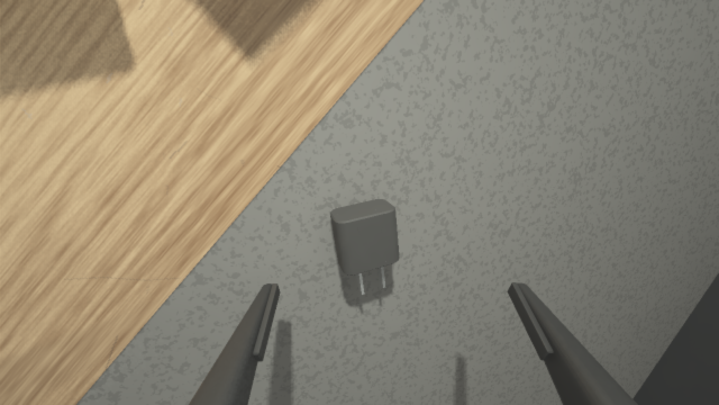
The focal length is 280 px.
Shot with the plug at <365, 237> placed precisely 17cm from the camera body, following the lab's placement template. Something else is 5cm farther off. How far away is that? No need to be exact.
22cm.
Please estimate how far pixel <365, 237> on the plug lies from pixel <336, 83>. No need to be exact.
9cm.
